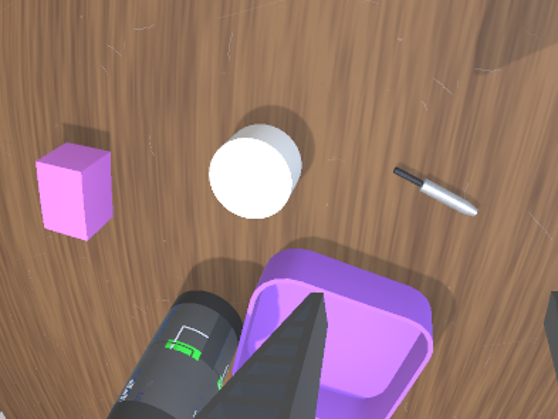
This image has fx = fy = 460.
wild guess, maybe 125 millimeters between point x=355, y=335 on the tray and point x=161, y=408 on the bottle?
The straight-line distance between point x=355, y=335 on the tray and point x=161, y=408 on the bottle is 143 millimeters.
